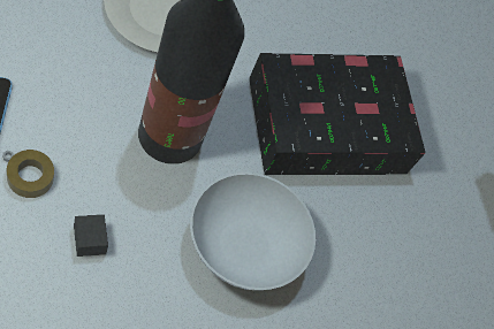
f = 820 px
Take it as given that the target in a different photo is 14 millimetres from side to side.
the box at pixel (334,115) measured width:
212 millimetres
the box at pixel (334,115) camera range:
1079 millimetres
